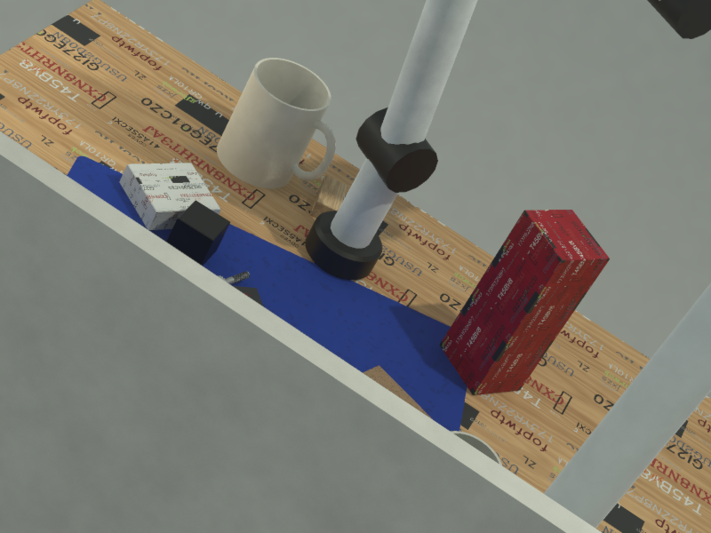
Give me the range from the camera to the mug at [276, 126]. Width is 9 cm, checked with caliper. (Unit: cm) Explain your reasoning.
Real size ≈ 9.0 cm (from the question)
Edges: (236, 106), (334, 152)
Size in pixels = √((334 − 236)² + (152 − 106)²) = 108 px
Focal length ≈ 1690 px
Depth = focal length × real size ÷ size in pixels = 1690 × 9.0 ÷ 108 = 140.8 cm
